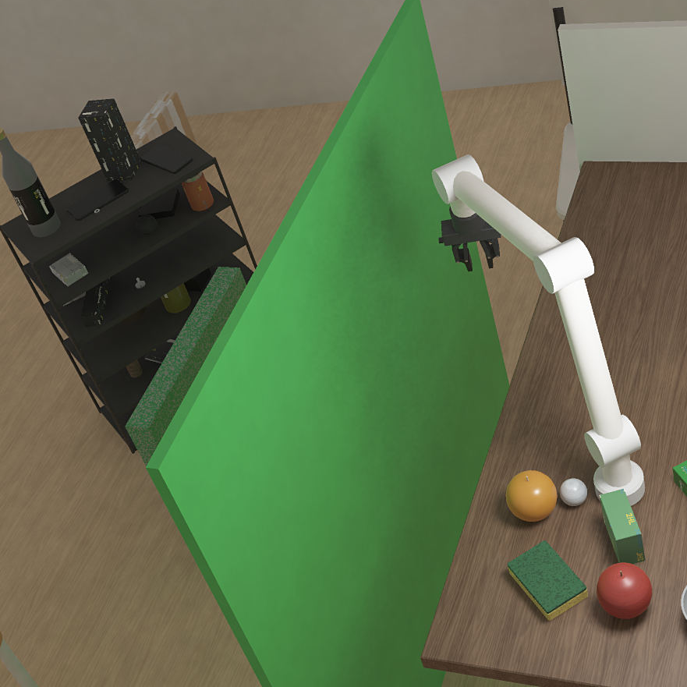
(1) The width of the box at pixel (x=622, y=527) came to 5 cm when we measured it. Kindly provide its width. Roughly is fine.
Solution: 5 cm
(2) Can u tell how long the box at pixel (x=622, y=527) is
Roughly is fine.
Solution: 13 cm end to end.
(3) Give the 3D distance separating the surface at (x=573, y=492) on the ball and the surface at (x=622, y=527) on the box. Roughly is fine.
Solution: Straight line: 14 cm.
